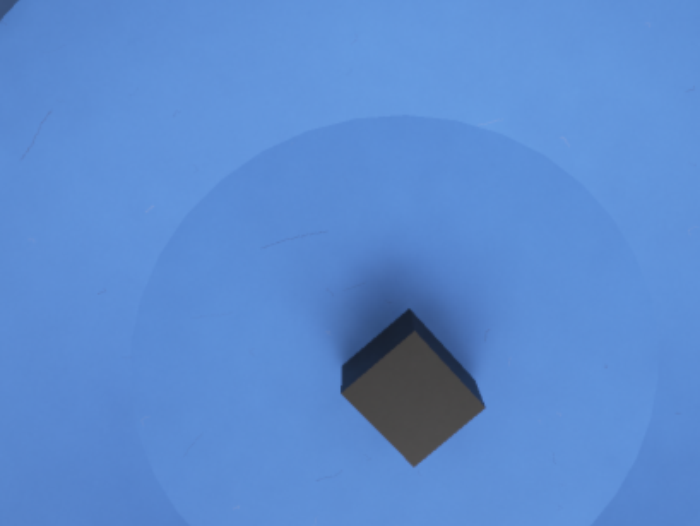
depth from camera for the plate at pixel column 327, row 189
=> Around 186 mm.
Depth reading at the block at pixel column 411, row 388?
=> Maybe 178 mm.
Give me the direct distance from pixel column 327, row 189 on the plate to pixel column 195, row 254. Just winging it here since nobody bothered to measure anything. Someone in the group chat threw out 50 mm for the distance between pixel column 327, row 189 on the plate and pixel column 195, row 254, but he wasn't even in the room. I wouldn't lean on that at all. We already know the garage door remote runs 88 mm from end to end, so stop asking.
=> It's about 30 mm.
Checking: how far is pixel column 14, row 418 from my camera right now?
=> Its depth is about 188 mm.
